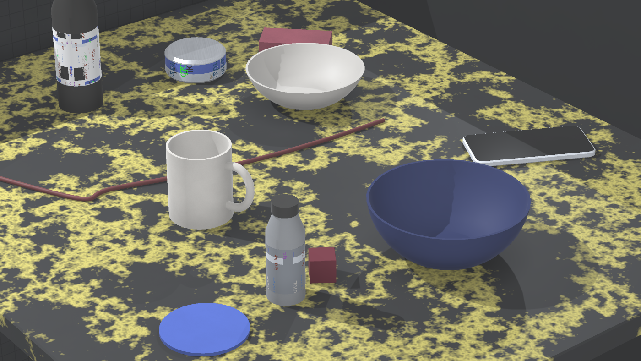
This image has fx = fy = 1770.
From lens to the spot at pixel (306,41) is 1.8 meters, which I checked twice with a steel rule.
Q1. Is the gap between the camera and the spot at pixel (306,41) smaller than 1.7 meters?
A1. no

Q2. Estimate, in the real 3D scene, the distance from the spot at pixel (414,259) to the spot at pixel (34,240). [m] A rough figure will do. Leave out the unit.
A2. 0.3

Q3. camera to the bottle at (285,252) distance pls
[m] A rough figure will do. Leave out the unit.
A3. 1.4

